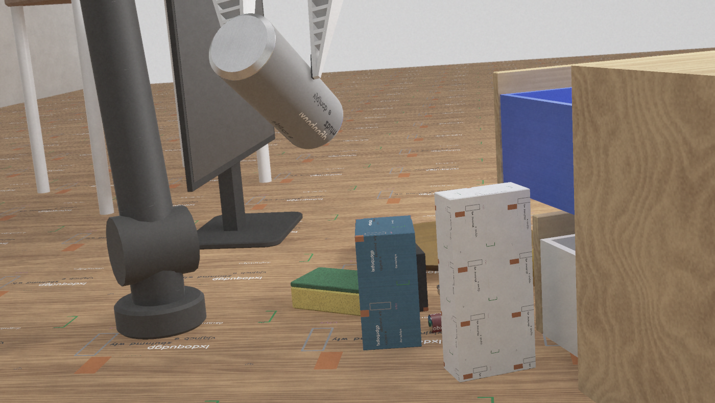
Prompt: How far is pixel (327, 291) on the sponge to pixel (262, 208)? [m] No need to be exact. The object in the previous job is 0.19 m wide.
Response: About 0.67 m.

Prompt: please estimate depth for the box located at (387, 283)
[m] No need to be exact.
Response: About 0.98 m.

